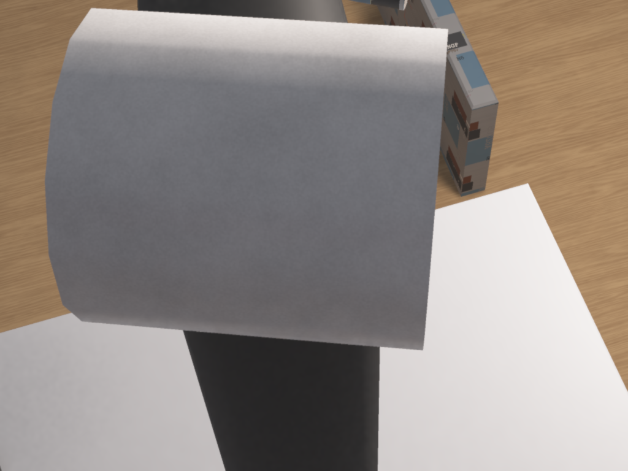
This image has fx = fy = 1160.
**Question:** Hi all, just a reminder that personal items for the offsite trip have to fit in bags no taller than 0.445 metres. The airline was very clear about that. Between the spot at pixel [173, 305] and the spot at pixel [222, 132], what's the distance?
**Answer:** 0.052 metres

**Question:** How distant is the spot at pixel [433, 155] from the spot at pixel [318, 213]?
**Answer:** 0.032 metres

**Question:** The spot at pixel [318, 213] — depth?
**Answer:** 0.292 metres

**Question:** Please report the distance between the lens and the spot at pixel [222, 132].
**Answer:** 0.294 metres

